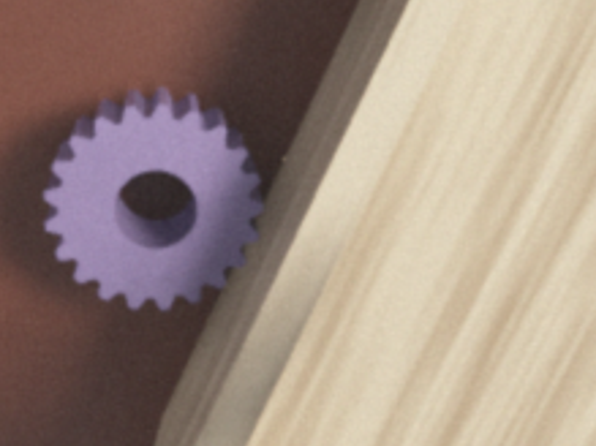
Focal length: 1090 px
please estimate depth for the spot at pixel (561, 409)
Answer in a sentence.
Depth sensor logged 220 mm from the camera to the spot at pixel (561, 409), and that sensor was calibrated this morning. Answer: The camera is 220 mm from the spot at pixel (561, 409).
